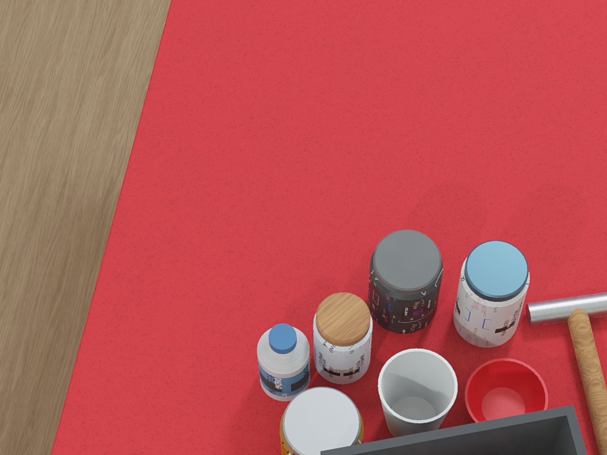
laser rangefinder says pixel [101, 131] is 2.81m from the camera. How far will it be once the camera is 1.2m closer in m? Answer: 1.61
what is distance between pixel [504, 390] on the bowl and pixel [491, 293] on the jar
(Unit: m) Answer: 0.15
